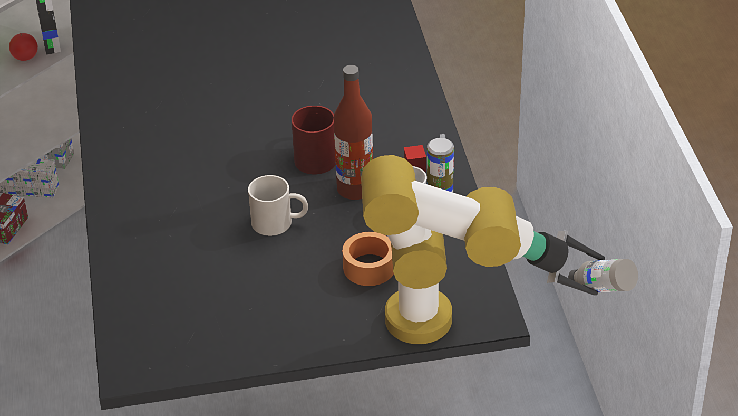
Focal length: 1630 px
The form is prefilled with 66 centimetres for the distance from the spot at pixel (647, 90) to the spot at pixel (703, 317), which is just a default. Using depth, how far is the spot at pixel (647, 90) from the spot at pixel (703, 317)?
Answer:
roughly 48 centimetres
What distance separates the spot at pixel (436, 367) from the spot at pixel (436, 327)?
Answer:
roughly 111 centimetres
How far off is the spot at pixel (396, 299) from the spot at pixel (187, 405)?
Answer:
roughly 113 centimetres
